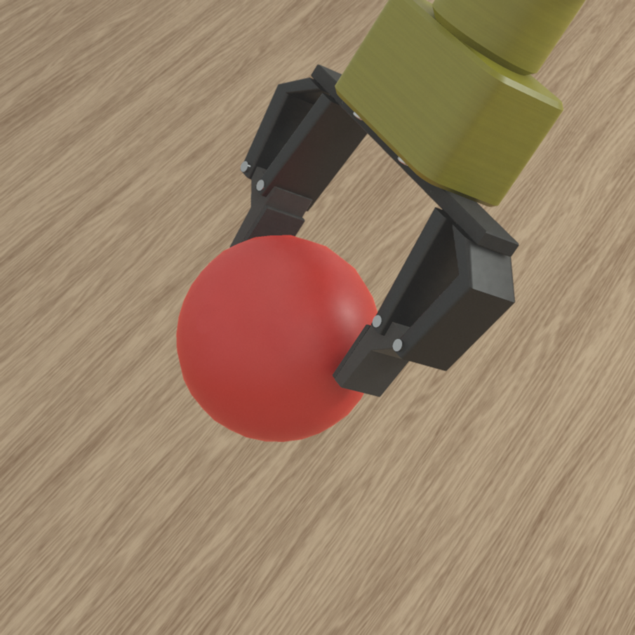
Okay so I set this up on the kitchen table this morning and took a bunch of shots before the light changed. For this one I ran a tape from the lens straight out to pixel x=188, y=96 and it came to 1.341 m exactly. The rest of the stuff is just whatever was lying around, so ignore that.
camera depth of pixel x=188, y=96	1.341 m
